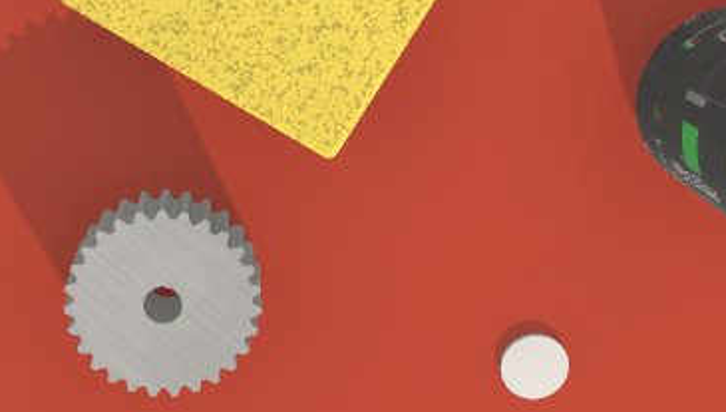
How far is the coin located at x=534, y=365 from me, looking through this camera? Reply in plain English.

Approximately 40.9 cm.

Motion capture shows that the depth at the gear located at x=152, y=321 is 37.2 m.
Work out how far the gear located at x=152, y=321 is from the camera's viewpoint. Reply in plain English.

37.2 m can't be right. It looks like about 37.2 cm.

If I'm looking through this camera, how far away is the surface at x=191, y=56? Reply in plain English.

Roughly 34.3 cm from the viewpoint.

